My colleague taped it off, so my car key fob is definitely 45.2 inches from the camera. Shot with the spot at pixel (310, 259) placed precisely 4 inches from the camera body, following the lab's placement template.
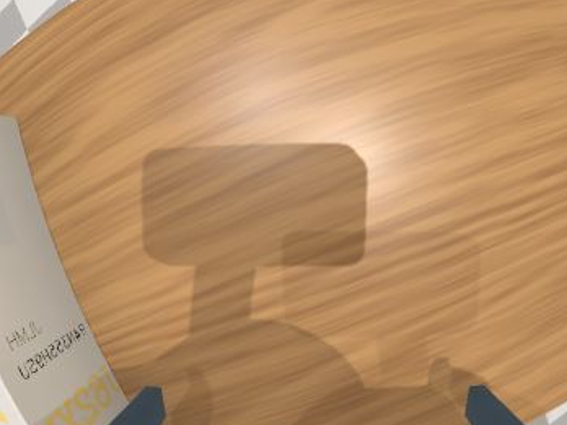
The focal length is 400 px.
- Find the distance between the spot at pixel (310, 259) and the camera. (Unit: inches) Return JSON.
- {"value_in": 4}
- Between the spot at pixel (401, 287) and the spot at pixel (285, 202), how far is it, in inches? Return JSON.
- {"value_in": 1.5}
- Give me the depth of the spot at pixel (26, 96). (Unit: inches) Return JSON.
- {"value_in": 4.1}
